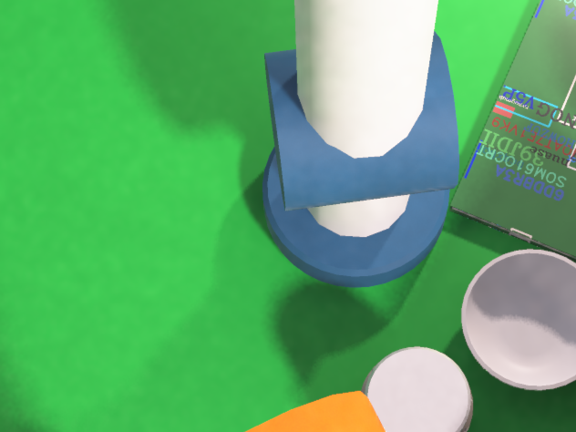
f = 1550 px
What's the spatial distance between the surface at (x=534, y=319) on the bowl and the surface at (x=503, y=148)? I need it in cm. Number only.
13.7

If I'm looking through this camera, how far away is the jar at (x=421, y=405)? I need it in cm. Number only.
102.7

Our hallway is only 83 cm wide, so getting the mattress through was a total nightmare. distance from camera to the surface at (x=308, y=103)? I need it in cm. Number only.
96.6

